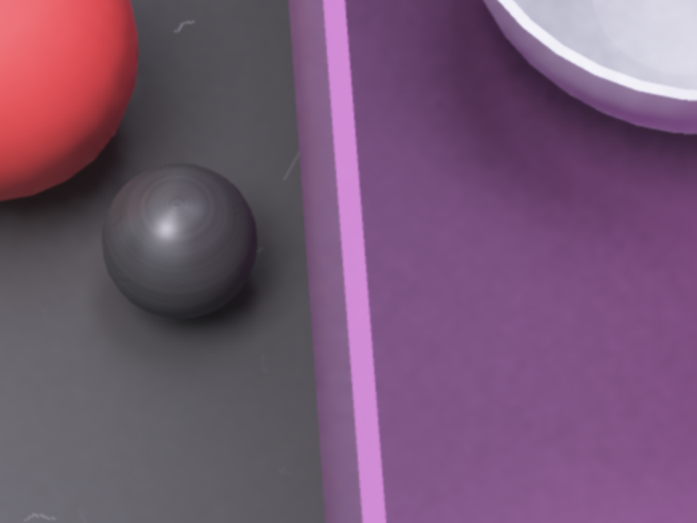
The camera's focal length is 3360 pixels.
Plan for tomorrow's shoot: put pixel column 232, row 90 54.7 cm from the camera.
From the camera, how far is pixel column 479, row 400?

92.1 cm

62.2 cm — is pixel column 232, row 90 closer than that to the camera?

no

